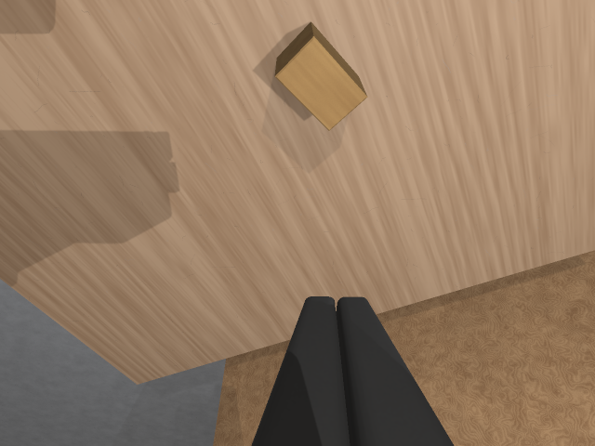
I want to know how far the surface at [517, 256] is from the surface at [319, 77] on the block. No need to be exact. Approx. 30 centimetres.
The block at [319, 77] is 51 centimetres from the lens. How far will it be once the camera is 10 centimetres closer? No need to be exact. 41 centimetres.
